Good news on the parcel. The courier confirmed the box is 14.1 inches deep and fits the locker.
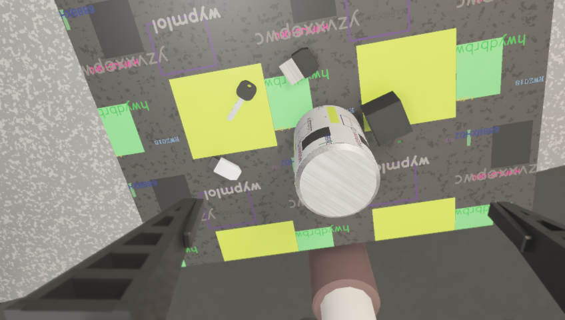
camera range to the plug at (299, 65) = 15.7 inches
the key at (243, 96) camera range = 16.6 inches
